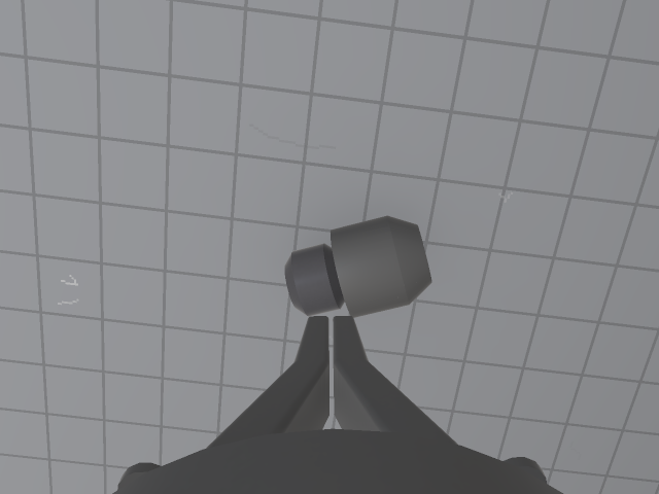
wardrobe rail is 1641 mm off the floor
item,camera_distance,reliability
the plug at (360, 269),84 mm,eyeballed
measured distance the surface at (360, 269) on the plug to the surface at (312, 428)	55 mm
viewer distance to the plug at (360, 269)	145 mm
